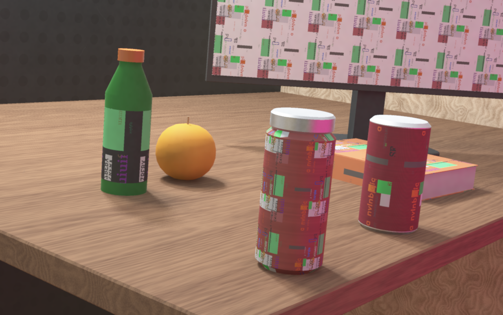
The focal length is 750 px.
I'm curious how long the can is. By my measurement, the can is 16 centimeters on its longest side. 16 centimeters
